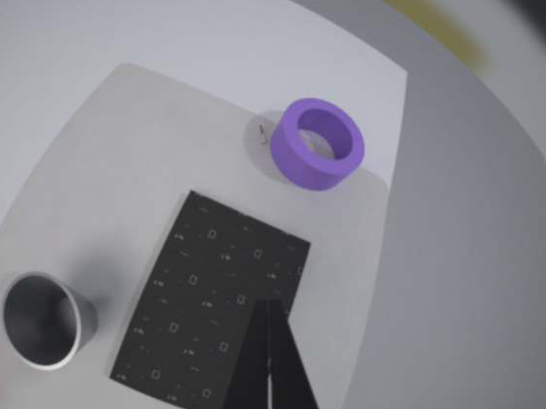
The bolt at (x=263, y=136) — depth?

34.9 cm

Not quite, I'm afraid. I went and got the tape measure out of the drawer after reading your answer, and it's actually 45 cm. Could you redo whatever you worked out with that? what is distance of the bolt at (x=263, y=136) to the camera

45 cm

